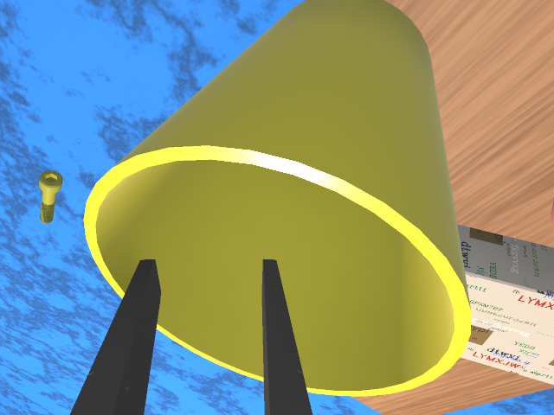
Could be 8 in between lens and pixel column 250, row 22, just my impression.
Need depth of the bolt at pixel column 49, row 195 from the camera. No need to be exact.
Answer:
11 in
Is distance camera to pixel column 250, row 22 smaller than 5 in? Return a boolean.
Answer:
False
